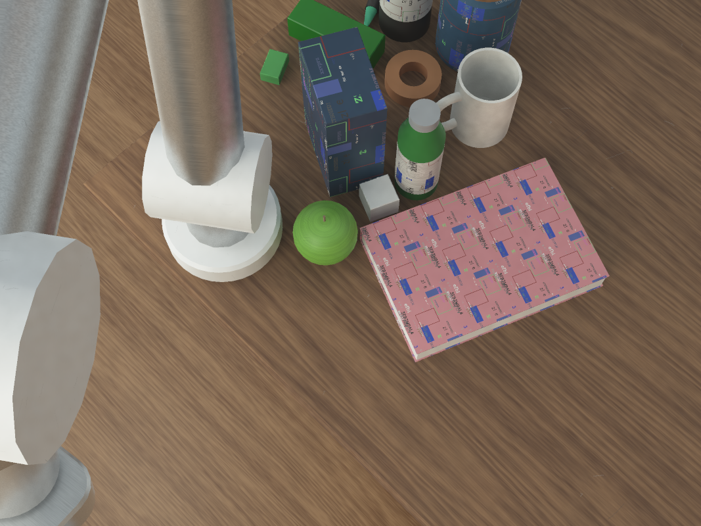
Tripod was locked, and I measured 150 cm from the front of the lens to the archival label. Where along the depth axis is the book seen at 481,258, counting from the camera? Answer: 103.7 cm.
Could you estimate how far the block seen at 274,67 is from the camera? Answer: 113.7 cm.
